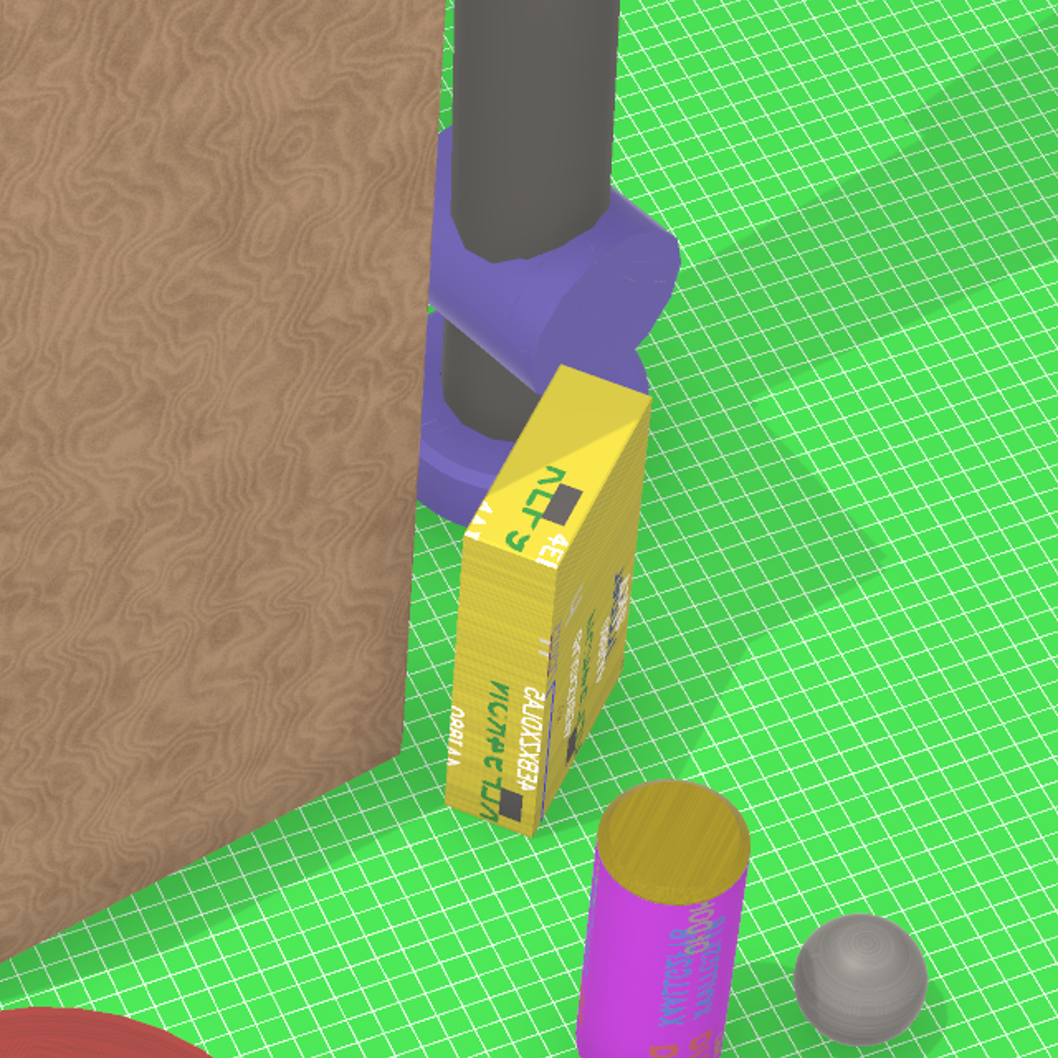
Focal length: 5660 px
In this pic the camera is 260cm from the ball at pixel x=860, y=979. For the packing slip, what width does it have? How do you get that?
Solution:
Distance from the camera = 260.0 cm, as given
Edges: (794, 980), (926, 980)
Span in the image = 926 - 794 = 132 px
Real span = distance from the camera × span in the image / focal length = 260.0 × 132 / 5660 = 6.1 cm
